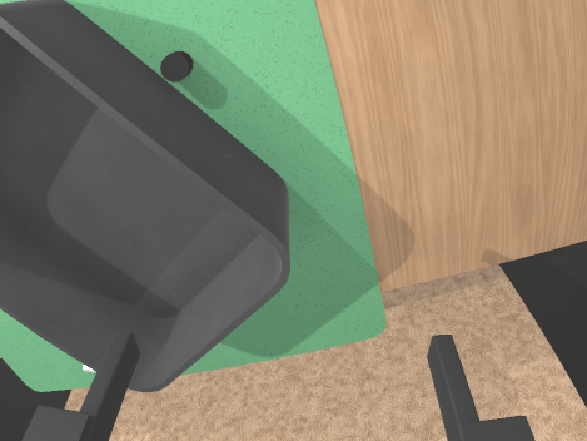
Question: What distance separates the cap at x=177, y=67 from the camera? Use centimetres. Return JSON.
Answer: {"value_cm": 22.7}

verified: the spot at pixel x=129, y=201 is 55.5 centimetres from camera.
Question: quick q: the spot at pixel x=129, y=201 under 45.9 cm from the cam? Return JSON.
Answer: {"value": false}

